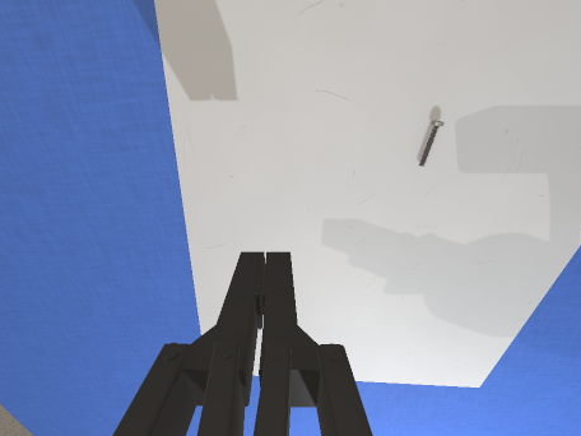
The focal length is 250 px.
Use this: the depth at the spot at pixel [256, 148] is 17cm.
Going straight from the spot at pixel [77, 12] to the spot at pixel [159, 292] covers 20.6cm.
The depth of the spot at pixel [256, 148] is 17cm.
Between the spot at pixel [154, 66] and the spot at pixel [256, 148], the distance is 7.5cm.
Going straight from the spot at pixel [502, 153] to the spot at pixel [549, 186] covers 4.8cm.
